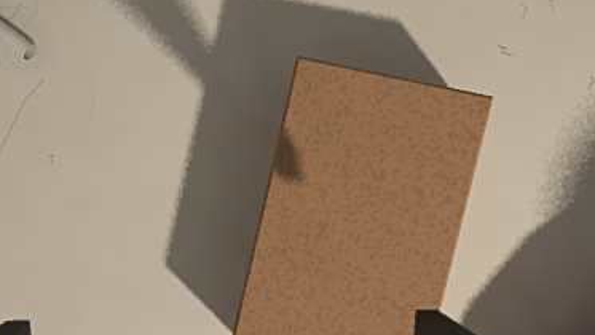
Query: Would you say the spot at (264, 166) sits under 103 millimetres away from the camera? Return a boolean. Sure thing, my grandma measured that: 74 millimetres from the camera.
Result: true
